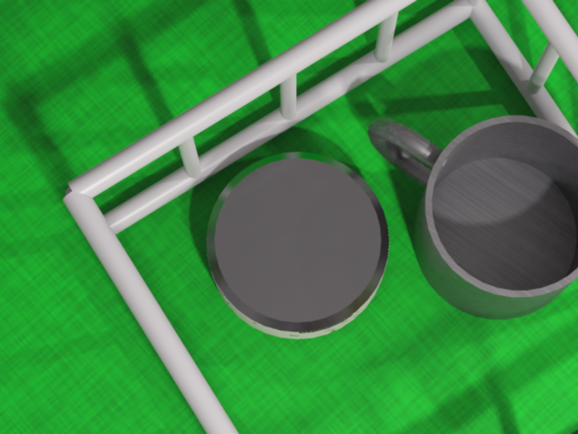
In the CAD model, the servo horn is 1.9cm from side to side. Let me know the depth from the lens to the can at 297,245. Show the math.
Physical size: about 8.4 cm
Opposite edges: (209, 220), (384, 269)
Size in the image = sqrt((384 - 209)^2 + (269 - 220)^2) = 182 px
Focal length: about 1670 px
Depth = focal length * physical size / size in the image = 1670 * 8.4 / 182 = 77.1 cm
